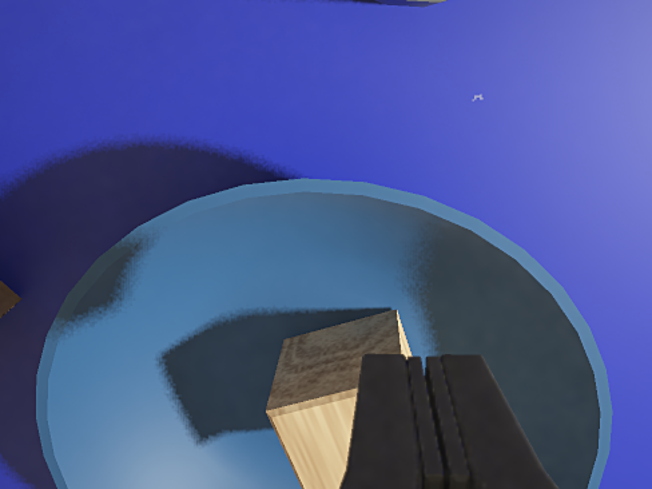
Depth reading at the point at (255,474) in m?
I'd estimate 0.189 m.

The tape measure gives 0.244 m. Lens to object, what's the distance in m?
It's 0.244 m away.

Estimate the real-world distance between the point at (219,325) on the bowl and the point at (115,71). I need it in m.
It comes to 0.102 m.

